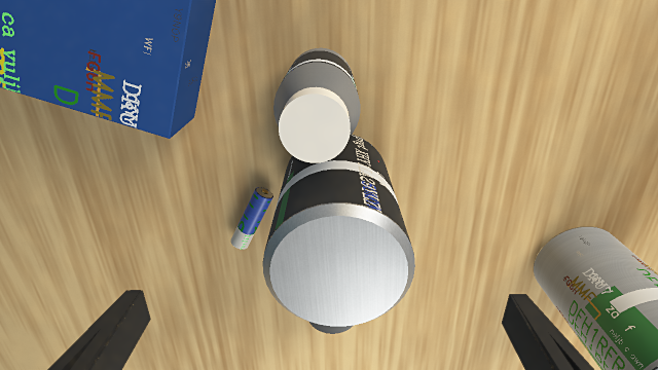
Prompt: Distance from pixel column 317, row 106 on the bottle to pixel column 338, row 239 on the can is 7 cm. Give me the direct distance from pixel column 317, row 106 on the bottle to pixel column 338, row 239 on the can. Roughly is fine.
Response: 7 cm

